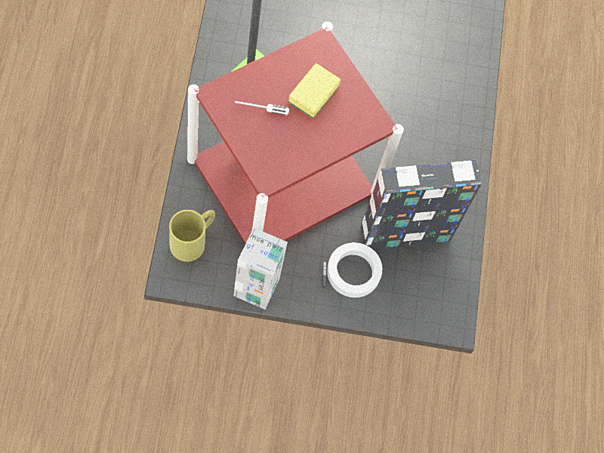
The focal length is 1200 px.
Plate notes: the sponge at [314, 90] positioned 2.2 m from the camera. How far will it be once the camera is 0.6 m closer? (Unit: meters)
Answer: 1.6 m
